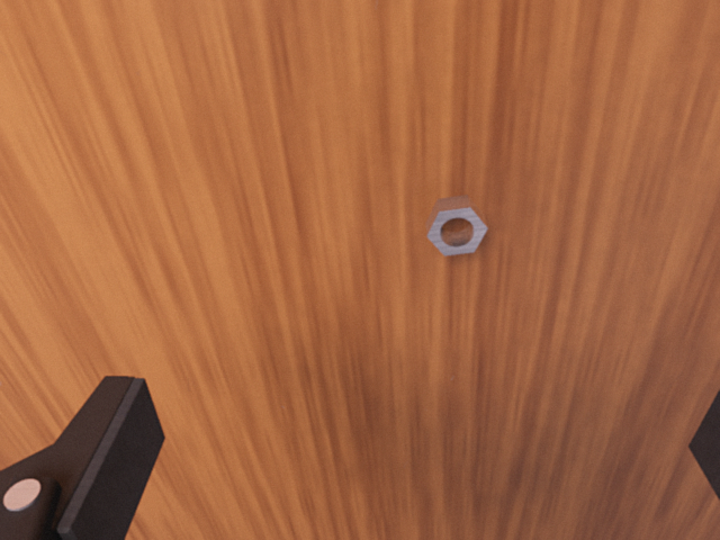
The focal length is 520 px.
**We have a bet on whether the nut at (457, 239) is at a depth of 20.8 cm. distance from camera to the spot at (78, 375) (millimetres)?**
222 millimeters

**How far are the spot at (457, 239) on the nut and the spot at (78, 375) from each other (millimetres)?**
170 millimeters

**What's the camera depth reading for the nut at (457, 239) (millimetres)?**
166 millimeters

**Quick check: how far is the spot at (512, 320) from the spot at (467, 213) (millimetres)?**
54 millimeters

